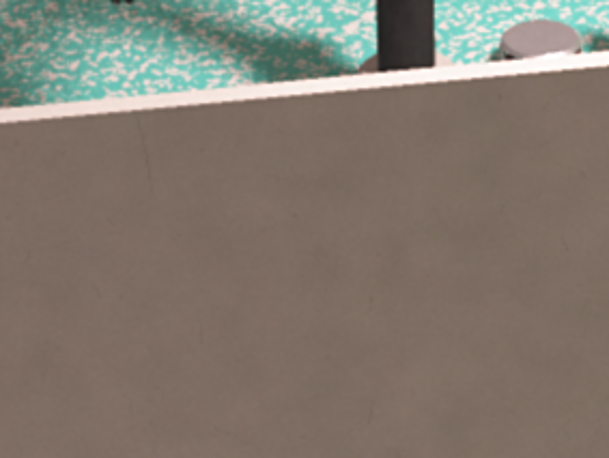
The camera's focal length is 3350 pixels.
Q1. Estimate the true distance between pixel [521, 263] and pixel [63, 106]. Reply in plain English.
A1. Approximately 1.2 ft.

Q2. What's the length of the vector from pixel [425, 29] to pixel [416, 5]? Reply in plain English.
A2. Looks like 0.1 ft.

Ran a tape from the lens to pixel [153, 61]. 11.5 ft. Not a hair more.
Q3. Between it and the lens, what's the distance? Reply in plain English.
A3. According to the information above, 11.5 ft.

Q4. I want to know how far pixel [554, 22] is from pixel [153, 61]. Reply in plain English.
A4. Straight line: 1.4 ft.

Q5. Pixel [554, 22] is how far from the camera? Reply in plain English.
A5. 11.4 ft from the camera.

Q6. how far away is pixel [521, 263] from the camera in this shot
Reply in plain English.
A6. 8.5 ft.

